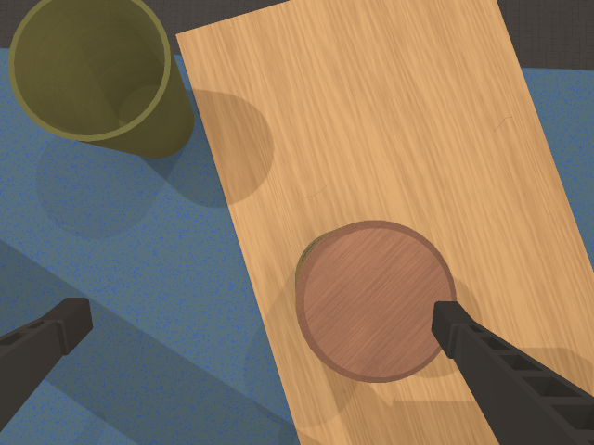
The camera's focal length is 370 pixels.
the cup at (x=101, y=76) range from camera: 0.25 m
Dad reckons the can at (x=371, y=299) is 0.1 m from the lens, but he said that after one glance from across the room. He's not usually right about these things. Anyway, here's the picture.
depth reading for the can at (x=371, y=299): 0.17 m
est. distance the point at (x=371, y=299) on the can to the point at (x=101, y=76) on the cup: 0.23 m
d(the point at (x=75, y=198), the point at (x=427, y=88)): 0.28 m
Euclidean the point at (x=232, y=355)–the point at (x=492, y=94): 0.28 m
